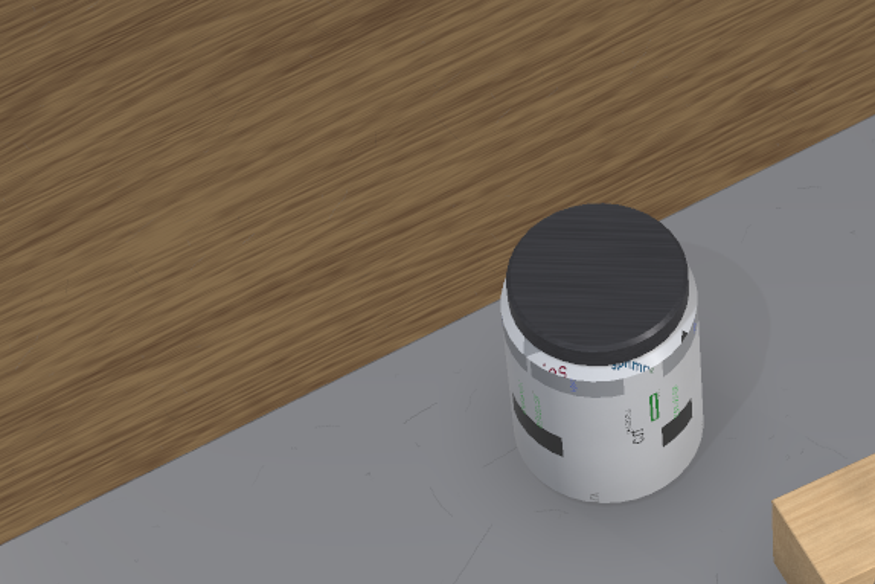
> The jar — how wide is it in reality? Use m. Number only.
0.09
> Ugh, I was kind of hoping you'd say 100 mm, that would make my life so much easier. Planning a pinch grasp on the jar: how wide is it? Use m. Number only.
0.09
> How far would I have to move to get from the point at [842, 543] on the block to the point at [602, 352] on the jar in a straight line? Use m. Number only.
0.14
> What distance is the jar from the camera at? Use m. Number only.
2.11
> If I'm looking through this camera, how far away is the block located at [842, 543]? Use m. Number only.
2.14
